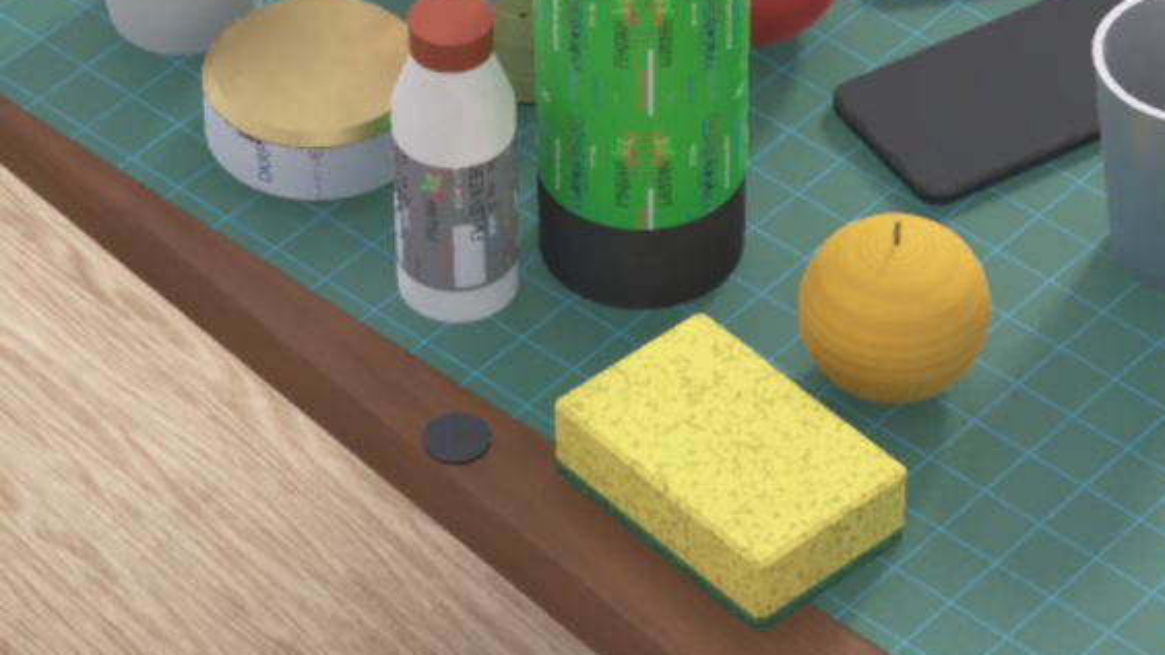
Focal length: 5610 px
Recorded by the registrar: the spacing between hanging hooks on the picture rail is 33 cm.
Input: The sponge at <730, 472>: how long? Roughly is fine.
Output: 11 cm
